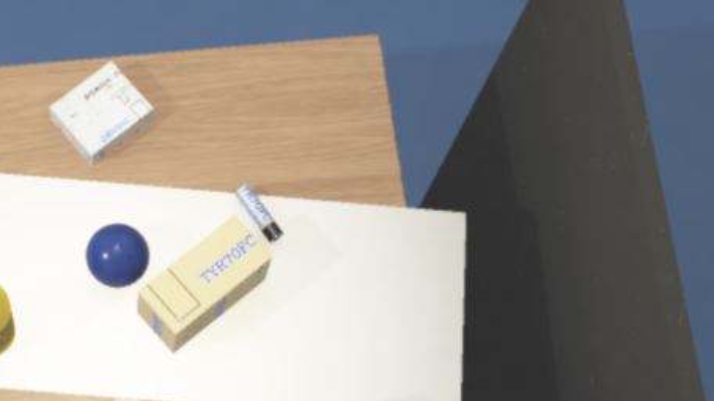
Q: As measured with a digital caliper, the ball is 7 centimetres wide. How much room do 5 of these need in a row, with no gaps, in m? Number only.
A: 0.35
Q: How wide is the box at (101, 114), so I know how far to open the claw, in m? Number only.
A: 0.1
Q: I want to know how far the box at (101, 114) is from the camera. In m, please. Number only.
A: 1.75
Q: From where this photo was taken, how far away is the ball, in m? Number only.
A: 1.67
